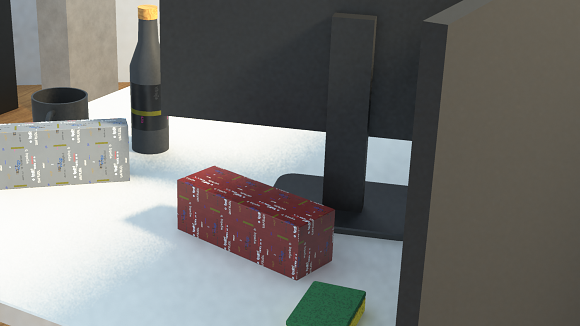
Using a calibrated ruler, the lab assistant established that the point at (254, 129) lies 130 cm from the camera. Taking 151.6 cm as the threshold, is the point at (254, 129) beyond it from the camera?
No.

